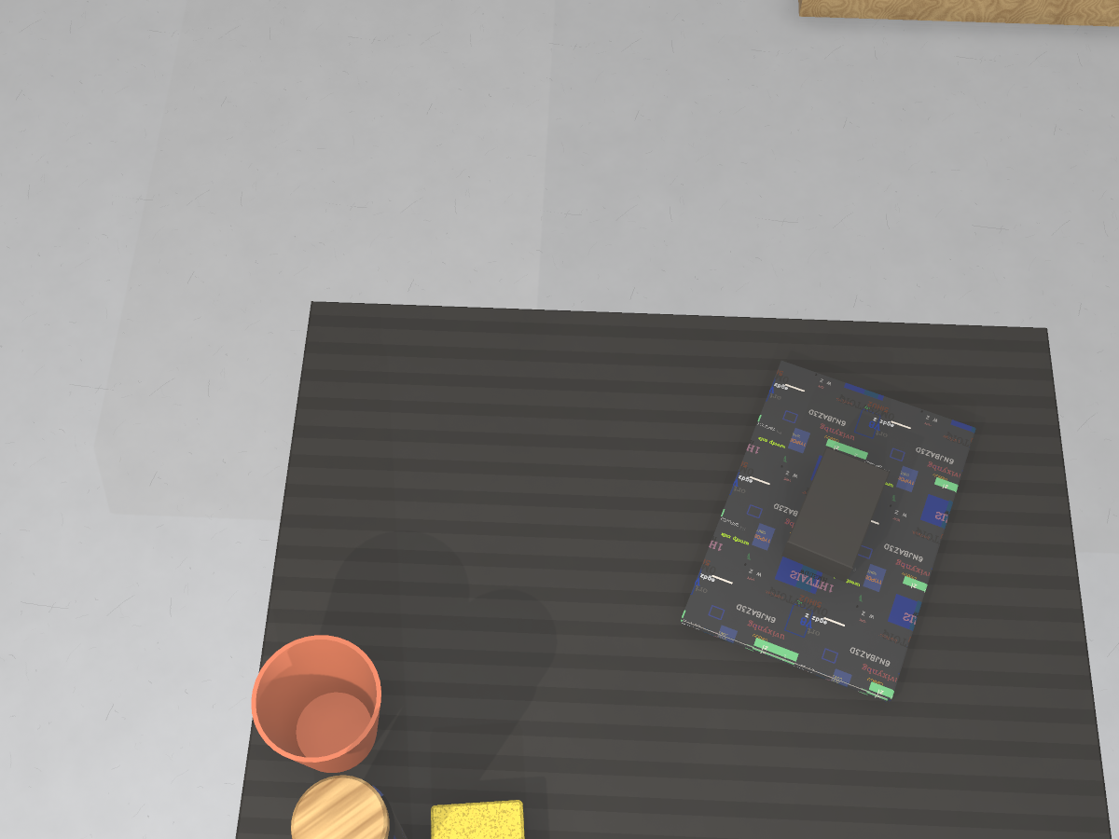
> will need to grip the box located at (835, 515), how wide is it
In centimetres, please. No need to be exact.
5 centimetres.
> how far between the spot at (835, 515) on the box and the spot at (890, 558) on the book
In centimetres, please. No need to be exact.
6 centimetres.
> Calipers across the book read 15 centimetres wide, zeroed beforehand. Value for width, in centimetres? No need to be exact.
15 centimetres.
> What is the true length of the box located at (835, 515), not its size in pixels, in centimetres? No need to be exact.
8 centimetres.
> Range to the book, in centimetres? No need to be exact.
101 centimetres.
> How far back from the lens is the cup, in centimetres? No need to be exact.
97 centimetres.
